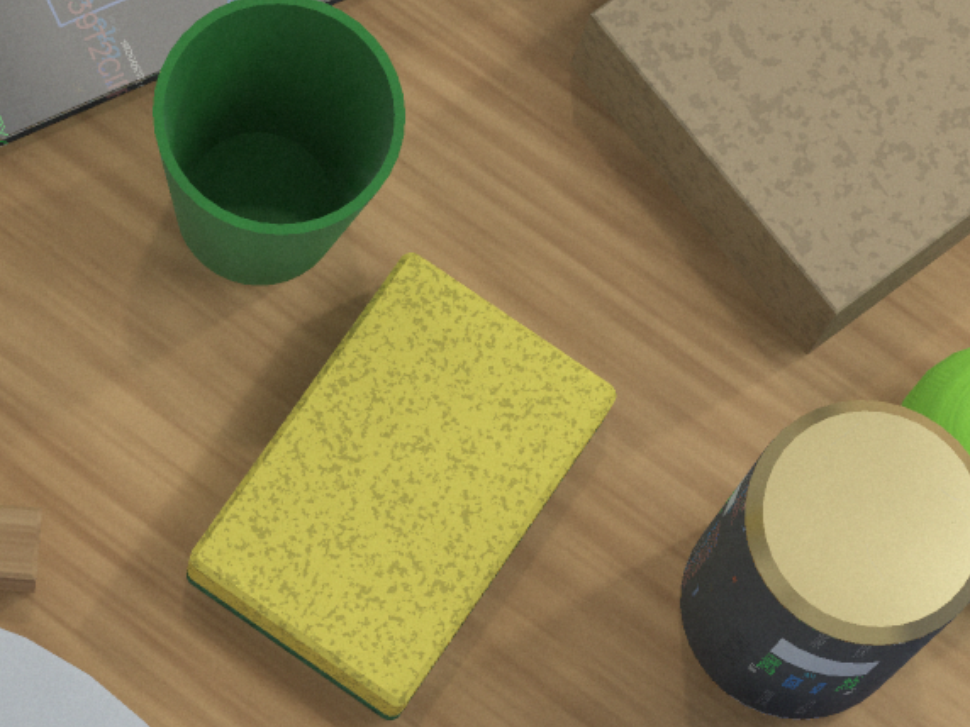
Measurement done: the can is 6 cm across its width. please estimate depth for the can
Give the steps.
Actual span = 6.0 cm, as given
Edge pixels: (747, 473), (921, 647)
Span in pixels = sqrt((921 - 747)**2 + (647 - 473)**2) = 246 px
Focal length ~ 4540 px
Depth = focal length * actual span / span in pixels = 4540 * 6.0 / 246 = 110.7 cm
